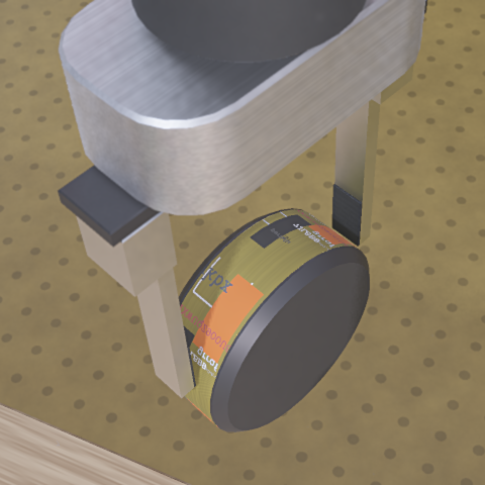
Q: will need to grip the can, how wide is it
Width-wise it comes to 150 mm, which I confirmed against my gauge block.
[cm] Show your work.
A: True span = 15.0 cm (given)
Answer: 15.0 cm
